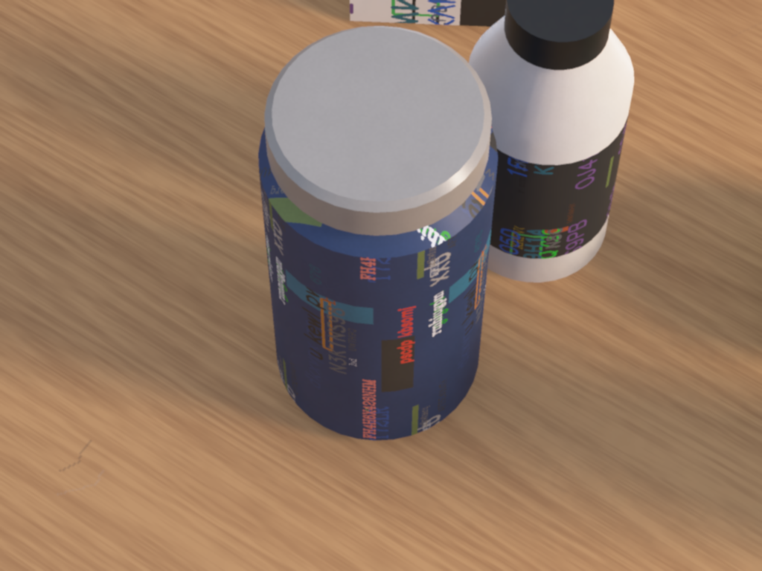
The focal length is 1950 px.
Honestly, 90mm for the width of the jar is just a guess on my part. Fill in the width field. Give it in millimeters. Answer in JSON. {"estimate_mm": 61}
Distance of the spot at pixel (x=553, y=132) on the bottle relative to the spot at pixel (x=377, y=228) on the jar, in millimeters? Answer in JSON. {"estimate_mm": 88}
